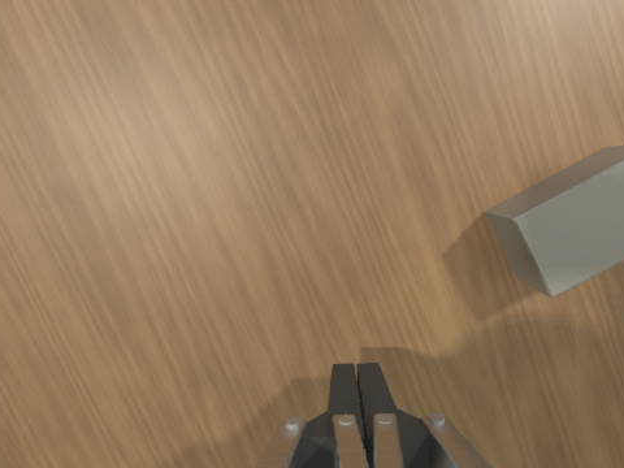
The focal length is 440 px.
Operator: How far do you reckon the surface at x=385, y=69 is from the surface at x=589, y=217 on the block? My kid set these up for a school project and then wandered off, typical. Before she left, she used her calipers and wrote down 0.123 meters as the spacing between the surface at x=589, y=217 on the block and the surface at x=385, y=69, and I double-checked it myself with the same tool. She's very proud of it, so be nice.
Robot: 0.123 meters.
